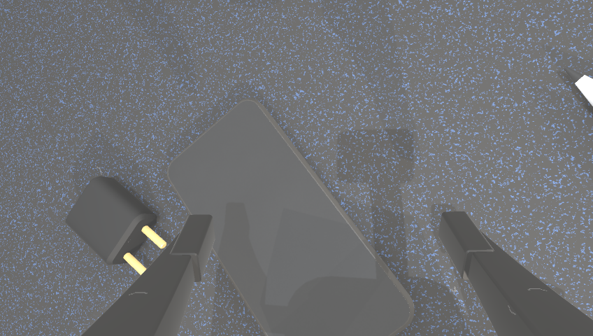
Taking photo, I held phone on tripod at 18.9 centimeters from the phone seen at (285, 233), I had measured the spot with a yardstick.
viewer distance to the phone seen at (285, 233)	18.9 centimeters
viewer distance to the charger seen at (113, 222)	20.3 centimeters
